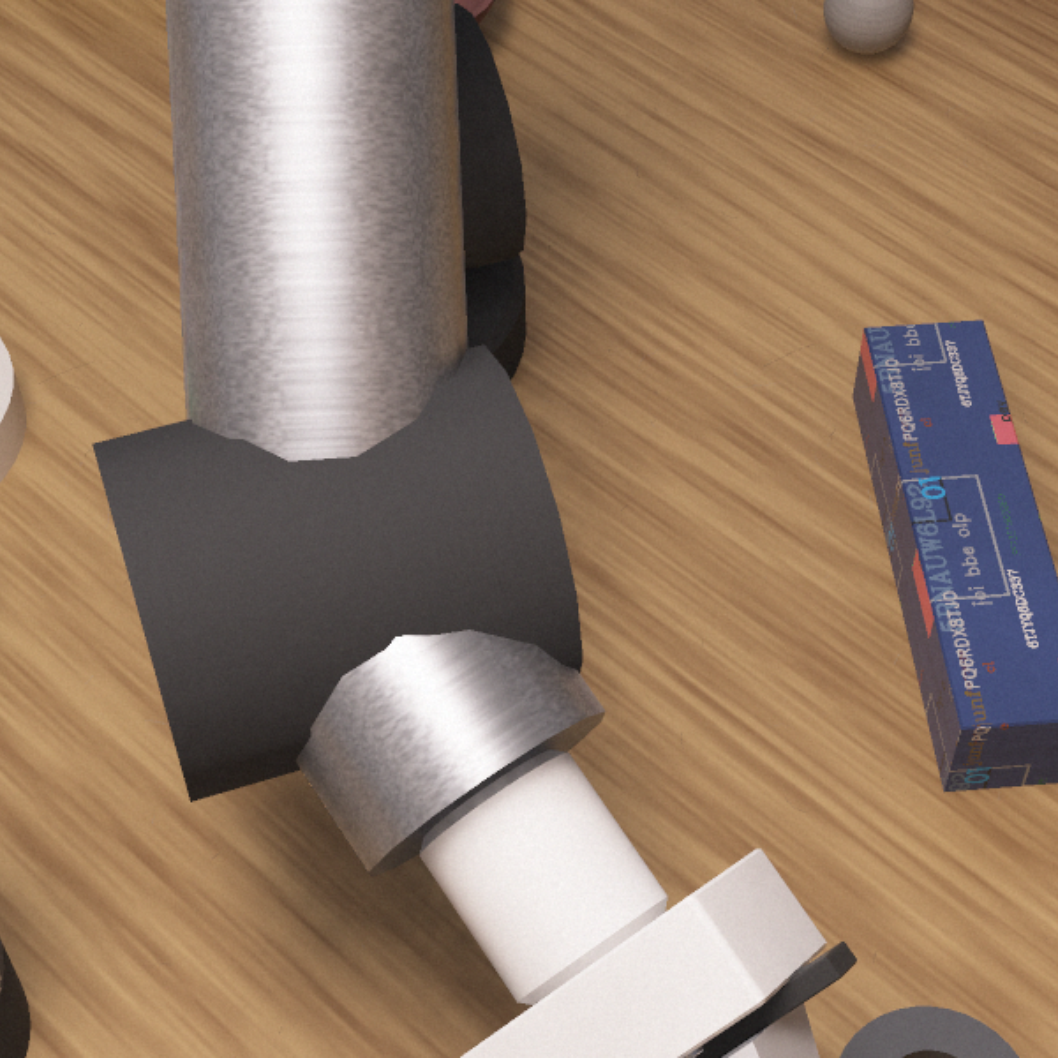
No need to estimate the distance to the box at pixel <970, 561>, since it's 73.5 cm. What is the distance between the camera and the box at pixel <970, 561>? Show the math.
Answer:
Depth = 73.5 cm (from the question)
So the depth is 73.5 cm.
